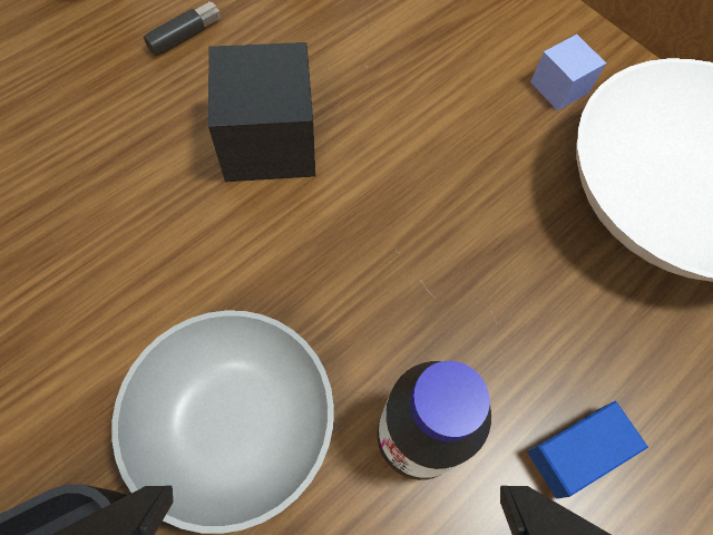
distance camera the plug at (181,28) approx. 42 centimetres
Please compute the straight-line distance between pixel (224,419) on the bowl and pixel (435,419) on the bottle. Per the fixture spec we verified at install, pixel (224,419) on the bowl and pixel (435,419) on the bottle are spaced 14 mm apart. That 14 mm doesn't fit this picture. I'd estimate 13.5 centimetres.
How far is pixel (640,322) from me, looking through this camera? approx. 35.7 centimetres
